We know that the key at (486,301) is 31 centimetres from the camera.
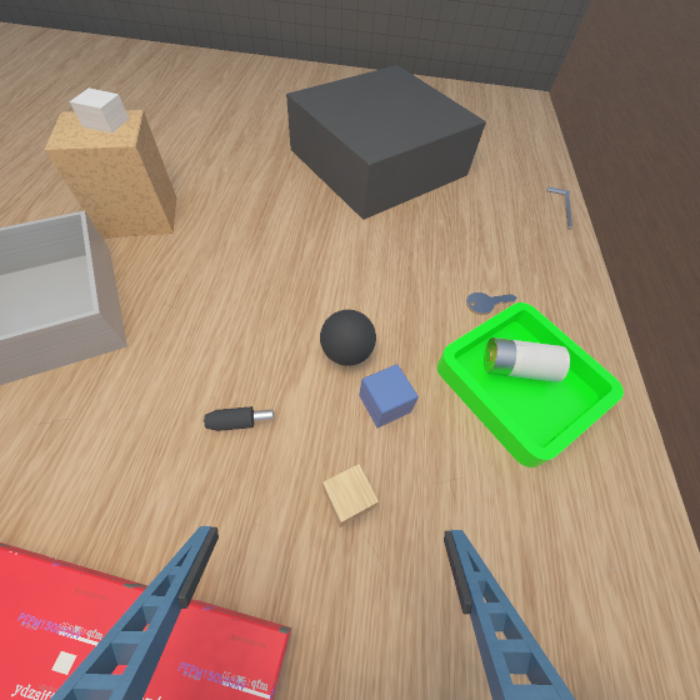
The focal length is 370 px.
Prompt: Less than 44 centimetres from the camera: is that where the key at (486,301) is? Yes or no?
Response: yes

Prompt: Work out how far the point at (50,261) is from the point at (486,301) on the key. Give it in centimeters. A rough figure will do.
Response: From the point at (486,301) on the key to the point at (50,261) it is 36 centimetres.

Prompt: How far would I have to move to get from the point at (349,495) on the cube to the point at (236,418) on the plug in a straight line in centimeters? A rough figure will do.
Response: Going straight from the point at (349,495) on the cube to the point at (236,418) on the plug covers 8 centimetres.

